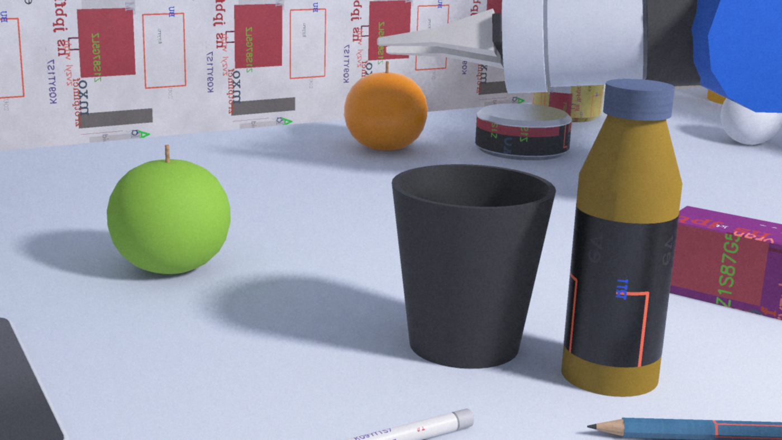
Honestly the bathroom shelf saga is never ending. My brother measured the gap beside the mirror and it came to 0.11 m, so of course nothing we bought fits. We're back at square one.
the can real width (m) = 0.083
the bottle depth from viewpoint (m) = 0.46
